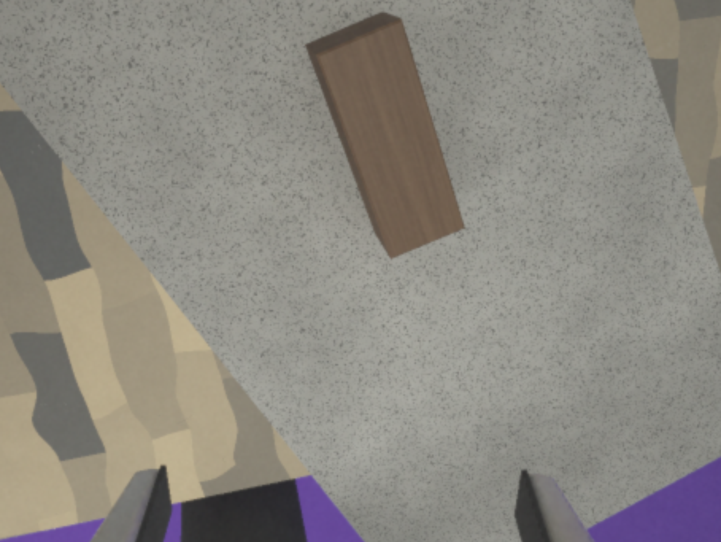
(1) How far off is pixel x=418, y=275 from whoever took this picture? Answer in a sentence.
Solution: The distance between the lens and pixel x=418, y=275 is 0.41 m.
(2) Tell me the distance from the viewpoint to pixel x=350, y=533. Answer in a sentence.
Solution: In camera coordinates, pixel x=350, y=533 has a depth of 1.46 m.
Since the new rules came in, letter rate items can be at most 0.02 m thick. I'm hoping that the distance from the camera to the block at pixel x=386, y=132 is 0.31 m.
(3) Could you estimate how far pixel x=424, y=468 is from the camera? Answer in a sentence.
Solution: The scene depth at pixel x=424, y=468 is 0.47 m.
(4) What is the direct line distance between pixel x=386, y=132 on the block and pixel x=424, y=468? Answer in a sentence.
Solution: In the real scene, pixel x=386, y=132 on the block and pixel x=424, y=468 are separated by 0.24 m, point to point.
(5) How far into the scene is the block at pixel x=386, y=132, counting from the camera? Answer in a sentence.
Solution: The scene depth at the block at pixel x=386, y=132 is 0.34 m.
